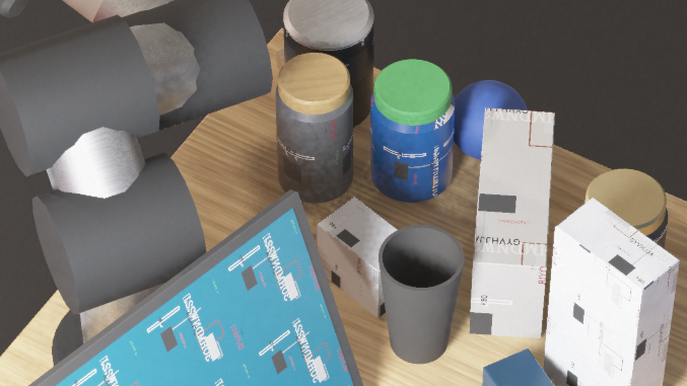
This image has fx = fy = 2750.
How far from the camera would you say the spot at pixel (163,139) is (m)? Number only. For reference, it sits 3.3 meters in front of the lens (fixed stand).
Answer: 3.3
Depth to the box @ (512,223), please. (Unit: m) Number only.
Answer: 2.1
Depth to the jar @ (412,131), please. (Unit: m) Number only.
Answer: 2.2
